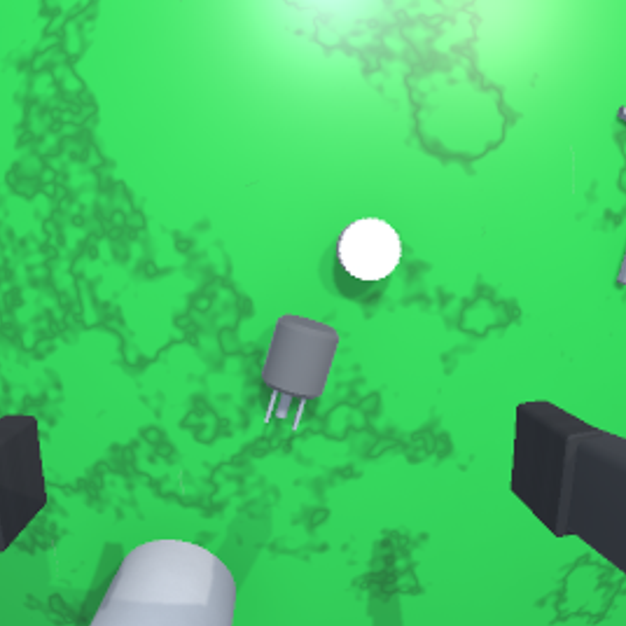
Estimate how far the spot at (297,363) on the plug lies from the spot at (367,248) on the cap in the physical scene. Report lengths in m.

~0.058 metres

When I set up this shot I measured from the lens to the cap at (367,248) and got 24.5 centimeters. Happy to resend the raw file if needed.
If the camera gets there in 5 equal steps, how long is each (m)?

0.049 metres

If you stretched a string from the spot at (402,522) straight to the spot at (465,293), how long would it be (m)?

~0.122 metres

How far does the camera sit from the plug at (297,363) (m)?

~0.234 metres

